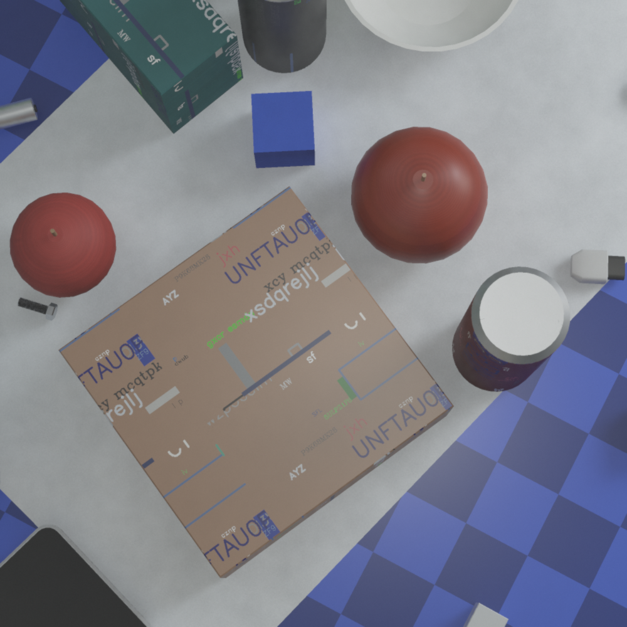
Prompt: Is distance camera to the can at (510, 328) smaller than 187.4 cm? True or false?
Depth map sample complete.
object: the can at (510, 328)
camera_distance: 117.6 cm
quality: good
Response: True

